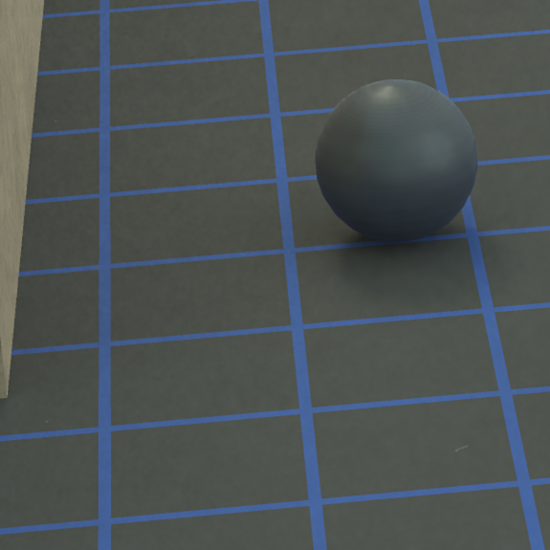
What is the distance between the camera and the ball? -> ~97.5 centimeters
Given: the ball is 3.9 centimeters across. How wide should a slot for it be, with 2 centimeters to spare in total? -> 5.9 centimeters
